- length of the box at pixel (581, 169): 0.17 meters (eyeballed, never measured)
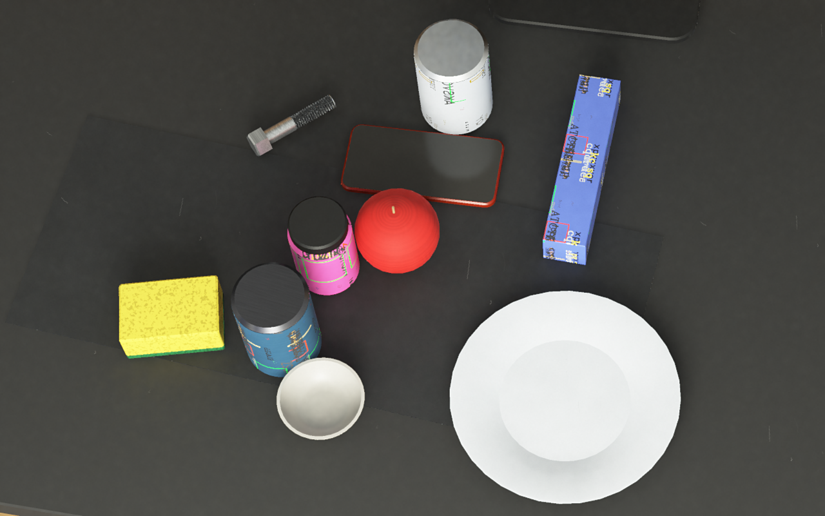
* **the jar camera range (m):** 1.96
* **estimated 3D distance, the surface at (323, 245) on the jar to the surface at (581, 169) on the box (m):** 0.28
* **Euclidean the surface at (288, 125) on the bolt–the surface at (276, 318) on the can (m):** 0.28
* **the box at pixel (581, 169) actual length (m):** 0.2
